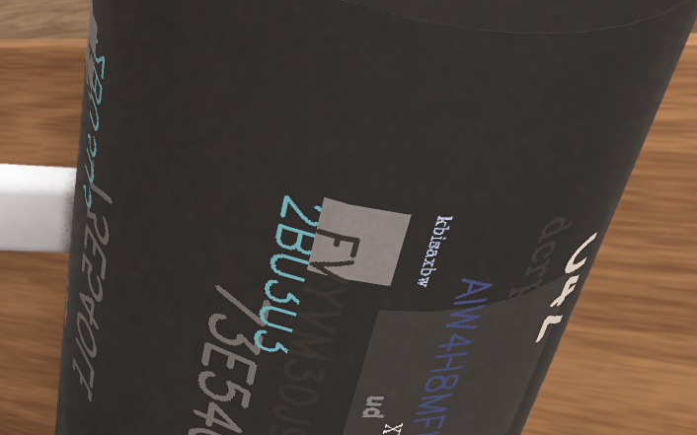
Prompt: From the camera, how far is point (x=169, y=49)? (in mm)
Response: 186 mm

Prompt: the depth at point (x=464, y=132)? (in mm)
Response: 179 mm

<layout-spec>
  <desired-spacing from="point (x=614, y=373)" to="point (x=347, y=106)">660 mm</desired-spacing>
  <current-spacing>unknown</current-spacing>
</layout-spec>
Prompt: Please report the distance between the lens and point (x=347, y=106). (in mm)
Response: 177 mm

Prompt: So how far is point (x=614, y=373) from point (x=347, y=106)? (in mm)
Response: 365 mm

